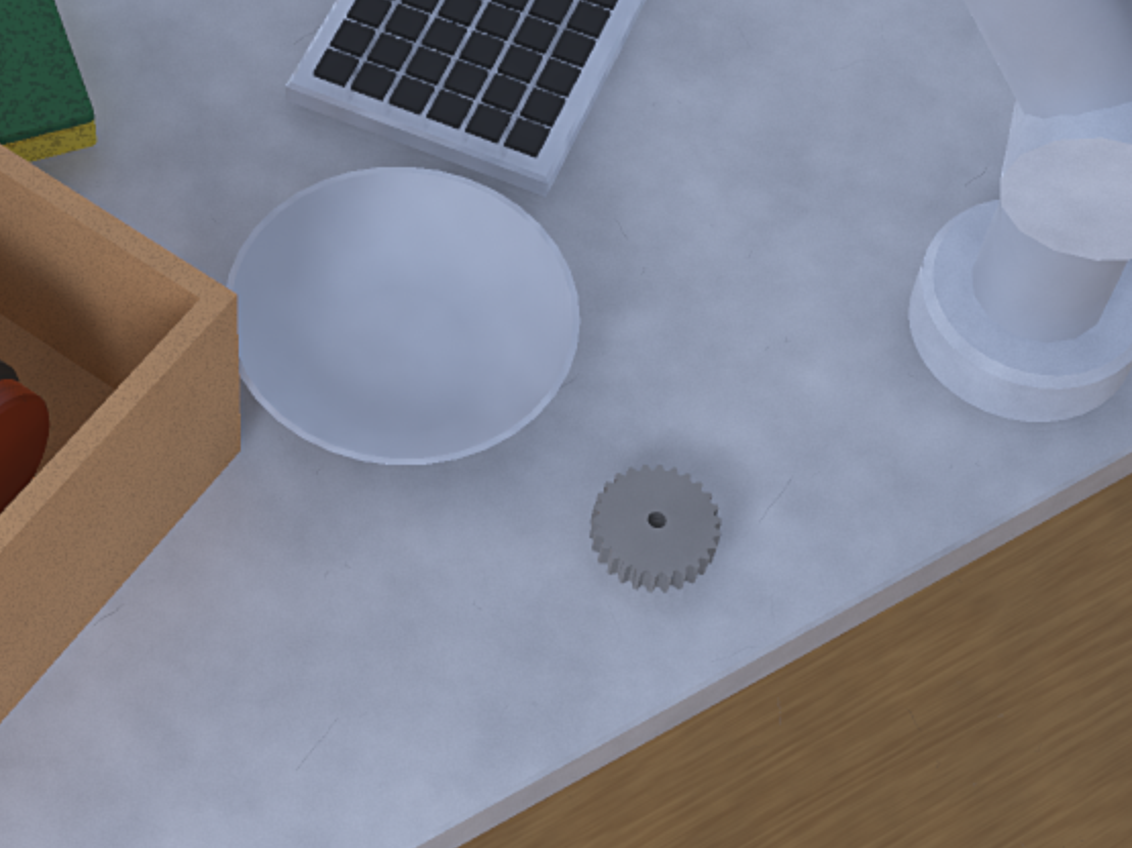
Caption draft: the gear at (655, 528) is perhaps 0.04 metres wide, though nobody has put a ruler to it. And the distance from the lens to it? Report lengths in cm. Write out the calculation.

Actual span ≈ 5.1 cm
Opposite edges: (594, 508), (714, 548)
Span in the image = √((714 − 594)² + (548 − 508)²) = 126 px
Focal length ≈ 2600 px
Distance from the camera = focal length × actual span ÷ span in the image = 2600 × 5.1 ÷ 126 = 105.2 cm
